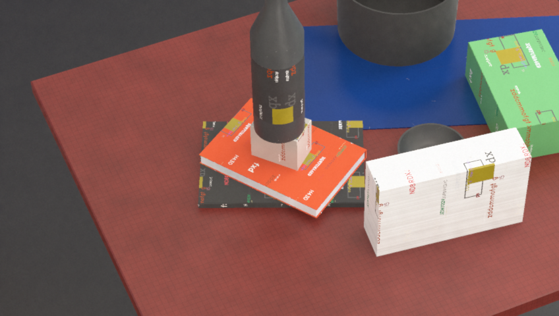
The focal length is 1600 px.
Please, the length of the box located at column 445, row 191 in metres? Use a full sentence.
The true length of the box located at column 445, row 191, not its pixel size, is 0.24 m.
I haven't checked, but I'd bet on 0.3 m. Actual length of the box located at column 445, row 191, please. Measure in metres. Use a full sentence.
The true length of the box located at column 445, row 191, not its pixel size, is 0.24 m.
